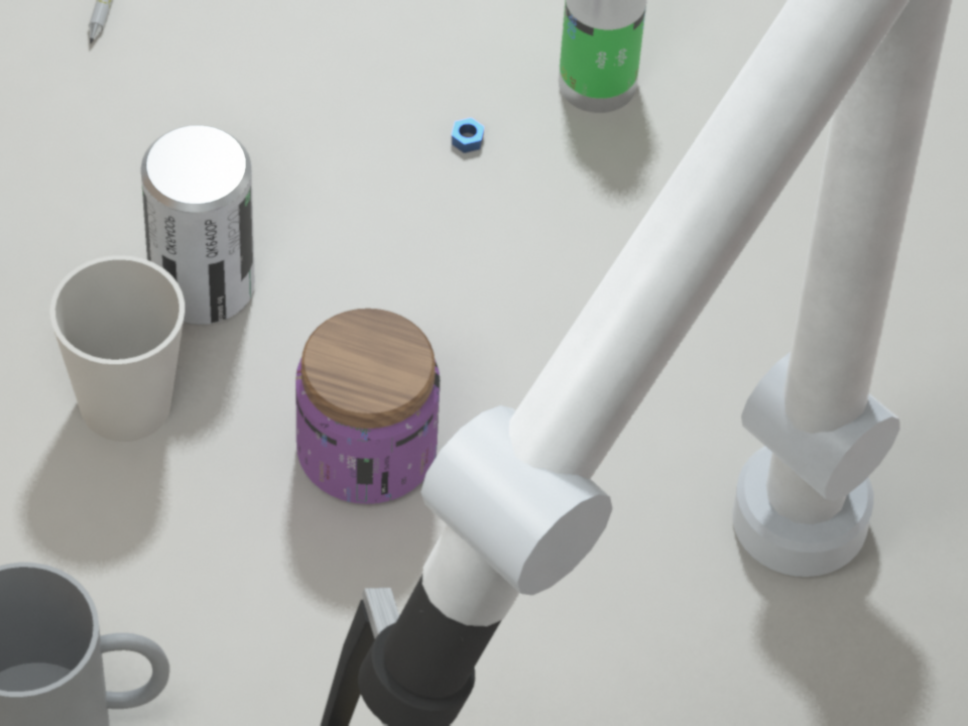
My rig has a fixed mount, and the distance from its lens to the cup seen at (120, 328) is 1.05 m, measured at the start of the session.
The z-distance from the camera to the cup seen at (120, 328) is 1.05 m.
